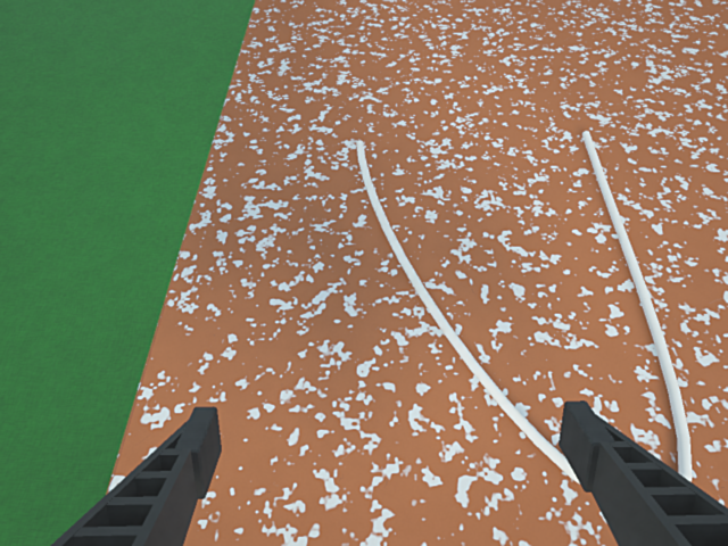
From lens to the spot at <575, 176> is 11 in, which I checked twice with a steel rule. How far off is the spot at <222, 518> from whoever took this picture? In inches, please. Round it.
7 in.
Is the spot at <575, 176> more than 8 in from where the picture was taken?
Yes
